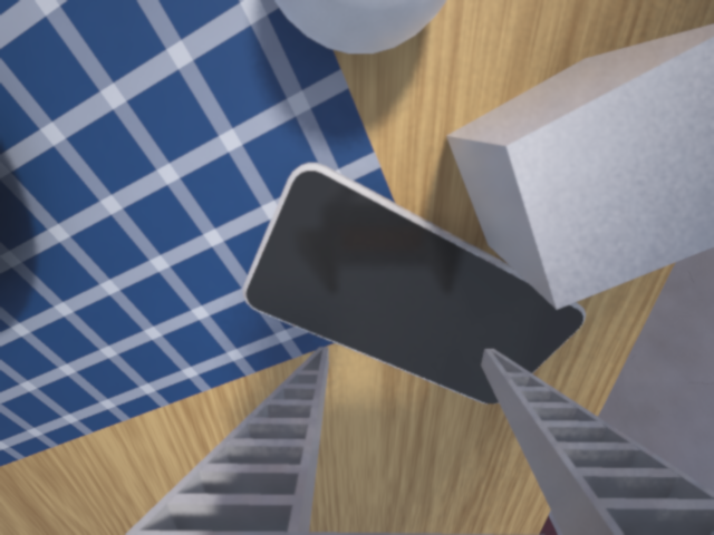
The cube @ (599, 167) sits 74 millimeters from the camera.
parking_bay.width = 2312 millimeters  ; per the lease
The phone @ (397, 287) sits 138 millimeters from the camera.
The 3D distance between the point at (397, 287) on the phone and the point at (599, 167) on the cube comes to 83 millimeters.
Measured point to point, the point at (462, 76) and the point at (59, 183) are 166 millimeters apart.
